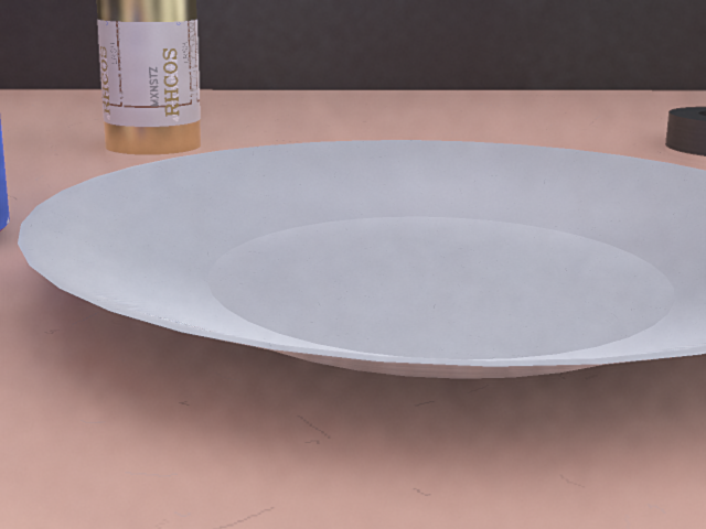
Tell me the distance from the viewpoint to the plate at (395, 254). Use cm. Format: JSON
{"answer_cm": 35.4}

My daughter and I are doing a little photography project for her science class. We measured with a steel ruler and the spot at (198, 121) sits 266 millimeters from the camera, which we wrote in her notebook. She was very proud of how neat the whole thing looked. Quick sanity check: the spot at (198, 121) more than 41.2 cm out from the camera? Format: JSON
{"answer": false}

